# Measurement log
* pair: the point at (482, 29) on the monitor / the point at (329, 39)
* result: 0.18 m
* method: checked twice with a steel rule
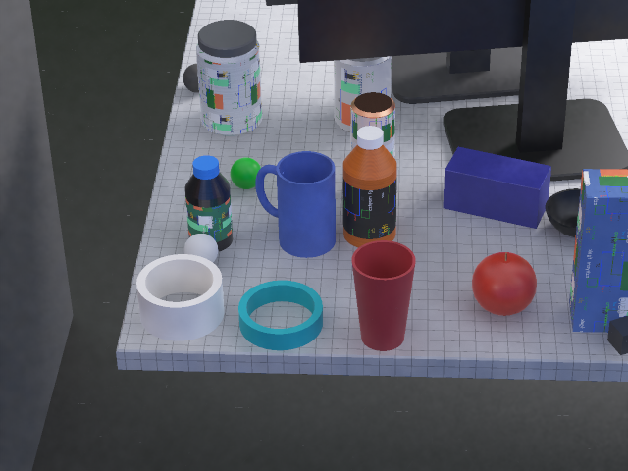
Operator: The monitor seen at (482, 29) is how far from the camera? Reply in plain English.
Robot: The depth is 1.9 m.
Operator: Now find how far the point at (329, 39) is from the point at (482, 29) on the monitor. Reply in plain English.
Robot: From what you told me, 0.18 m.
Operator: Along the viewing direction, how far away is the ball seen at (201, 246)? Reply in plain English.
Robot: The camera is 1.8 m from the ball seen at (201, 246).
